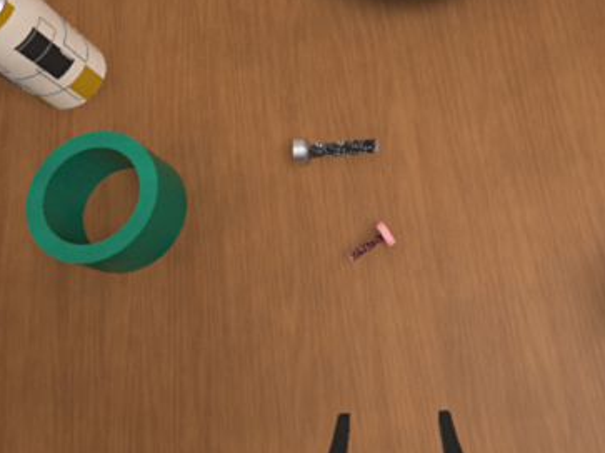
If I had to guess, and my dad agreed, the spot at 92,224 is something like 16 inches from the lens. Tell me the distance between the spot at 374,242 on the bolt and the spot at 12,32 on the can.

12 inches or so.

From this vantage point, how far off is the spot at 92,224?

That's 20 inches.

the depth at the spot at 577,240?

Depth: 15 inches.

